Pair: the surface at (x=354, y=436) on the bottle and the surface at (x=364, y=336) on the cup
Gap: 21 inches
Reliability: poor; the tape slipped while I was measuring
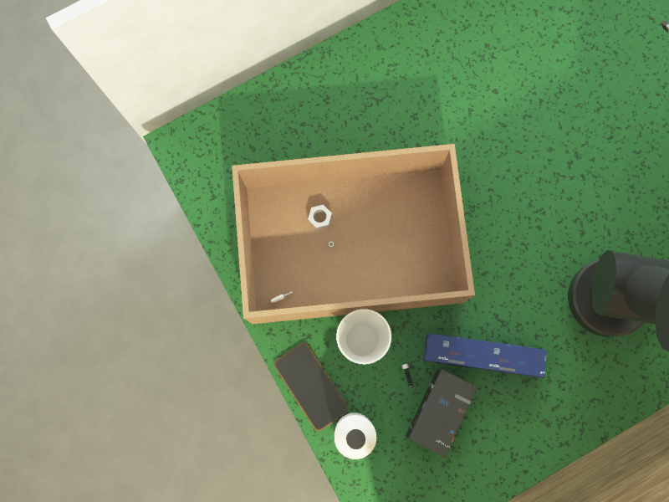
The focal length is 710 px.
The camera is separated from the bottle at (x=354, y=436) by 43 inches.
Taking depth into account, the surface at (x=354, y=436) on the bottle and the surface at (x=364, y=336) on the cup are 8.7 inches apart.
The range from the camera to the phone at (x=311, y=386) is 49.1 inches.
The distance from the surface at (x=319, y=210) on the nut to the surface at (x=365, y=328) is 9 inches.
